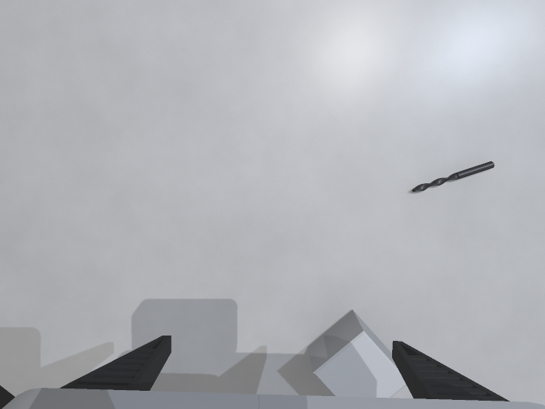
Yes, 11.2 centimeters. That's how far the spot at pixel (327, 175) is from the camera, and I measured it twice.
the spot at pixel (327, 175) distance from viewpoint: 11.2 centimeters
